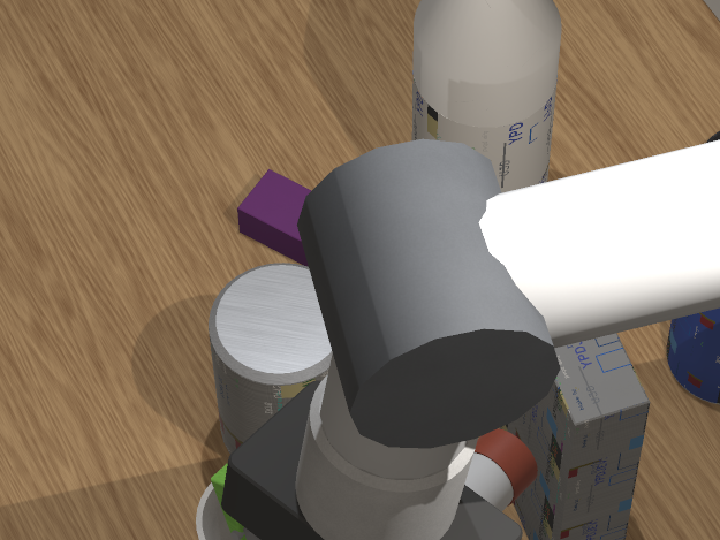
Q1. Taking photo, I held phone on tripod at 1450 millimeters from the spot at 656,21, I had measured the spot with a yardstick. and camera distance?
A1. 1450 millimeters.

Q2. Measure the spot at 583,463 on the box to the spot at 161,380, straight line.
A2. 291 millimeters.

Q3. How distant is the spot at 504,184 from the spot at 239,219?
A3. 174 millimeters.

